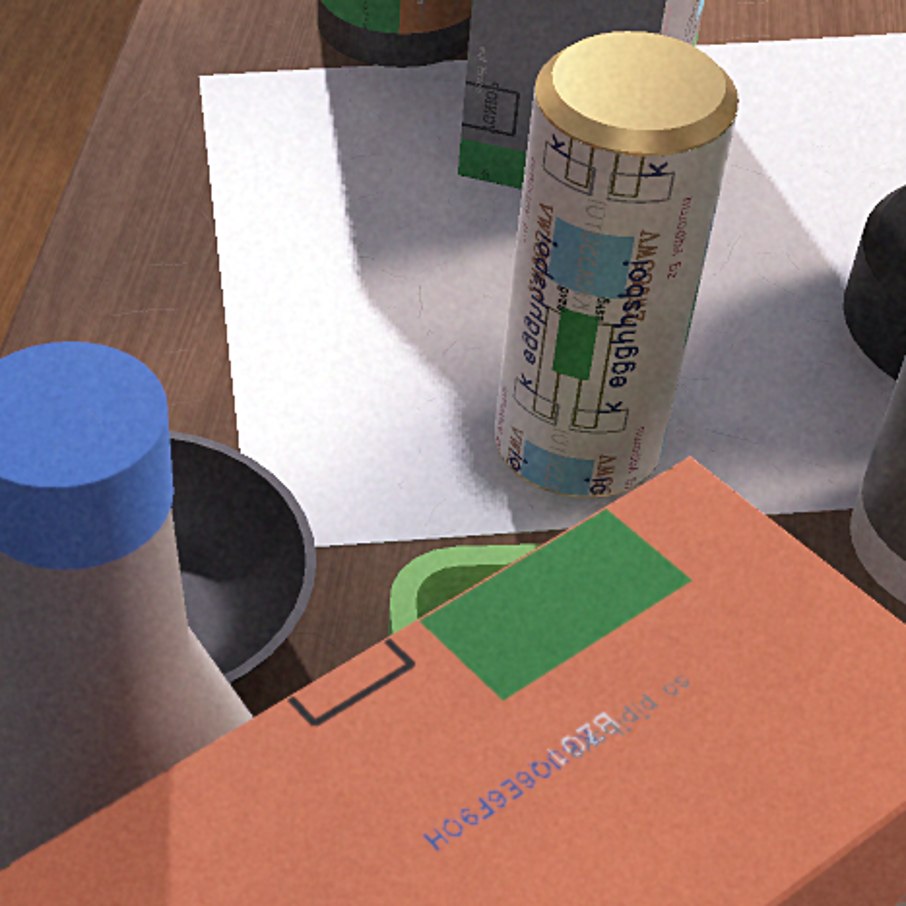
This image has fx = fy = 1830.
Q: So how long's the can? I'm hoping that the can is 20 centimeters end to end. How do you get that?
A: Distance from the camera ≈ 52.2 cm
Edges: (550, 492), (650, 33)
Span in the image = sqrt((650 - 550)^2 + (492 - 33)^2) = 470 px
Actual span = distance from the camera * span in the image / focal length = 52.2 * 470 / 1830 = 13.4 cm
